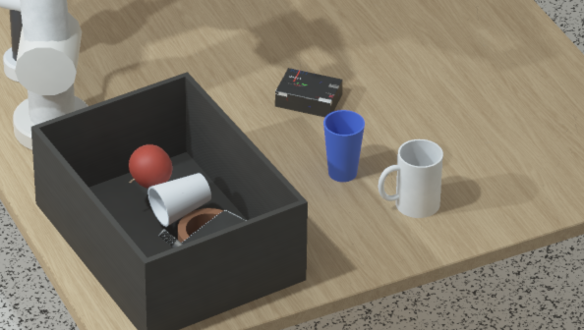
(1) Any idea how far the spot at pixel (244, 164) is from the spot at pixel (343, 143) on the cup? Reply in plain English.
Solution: In the real scene, the spot at pixel (343, 143) on the cup and the spot at pixel (244, 164) are separated by 0.19m, point to point.
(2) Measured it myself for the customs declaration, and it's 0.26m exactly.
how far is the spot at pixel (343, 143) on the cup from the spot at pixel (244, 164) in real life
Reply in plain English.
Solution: The spot at pixel (343, 143) on the cup and the spot at pixel (244, 164) are 0.26m apart.
